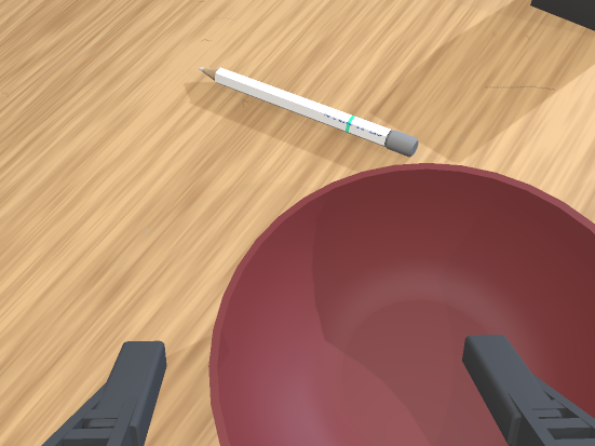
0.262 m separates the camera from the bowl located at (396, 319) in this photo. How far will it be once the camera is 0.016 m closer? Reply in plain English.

That would be 0.246 m.

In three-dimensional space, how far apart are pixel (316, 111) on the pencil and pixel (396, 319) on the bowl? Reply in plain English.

Between pixel (316, 111) on the pencil and pixel (396, 319) on the bowl, the distance is 0.14 m.

